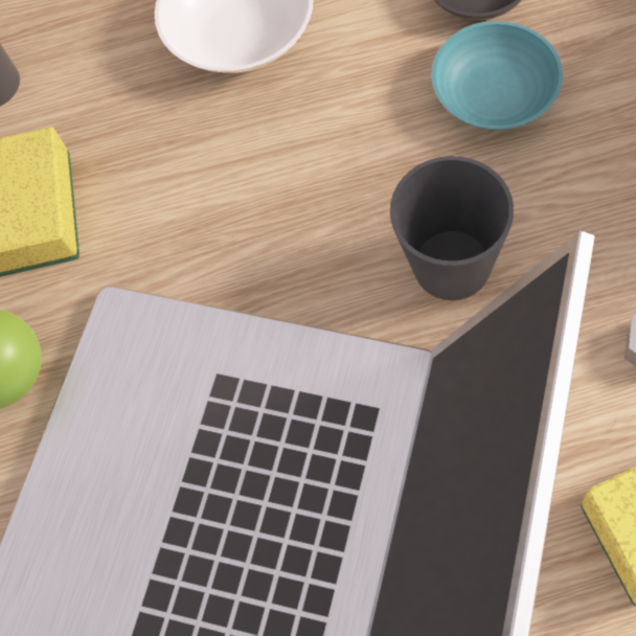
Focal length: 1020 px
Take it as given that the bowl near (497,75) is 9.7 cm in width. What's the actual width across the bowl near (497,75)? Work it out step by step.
Real span ≈ 9.7 cm (as stated)
No estimate is needed, so the answer is 9.7 cm.
